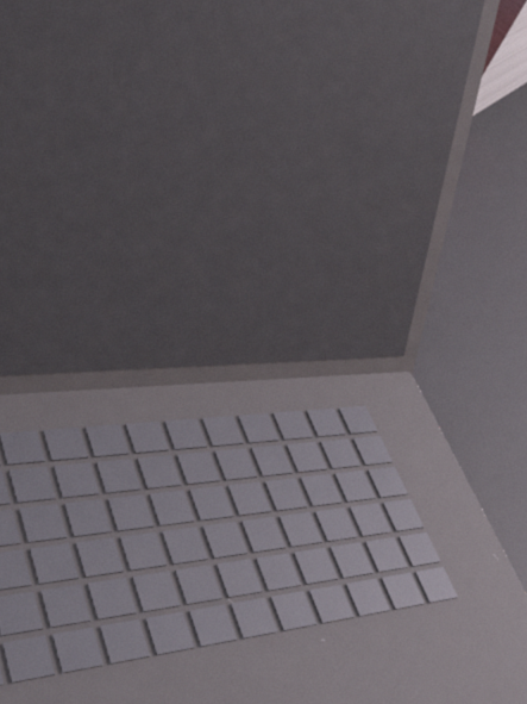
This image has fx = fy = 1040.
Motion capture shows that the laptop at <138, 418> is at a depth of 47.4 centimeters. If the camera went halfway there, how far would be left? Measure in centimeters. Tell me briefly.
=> It works out to 23.7 centimeters.
